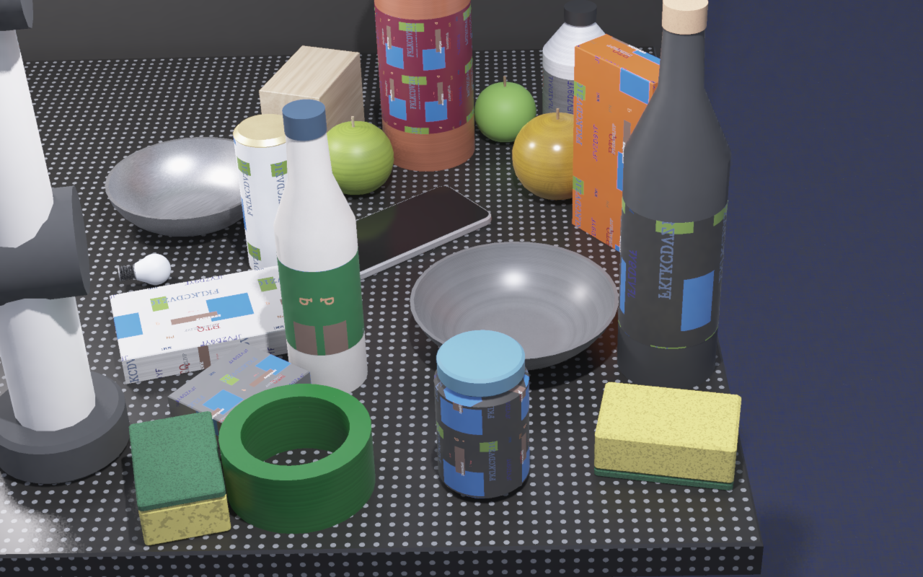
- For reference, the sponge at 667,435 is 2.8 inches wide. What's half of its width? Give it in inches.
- 1.4 inches.
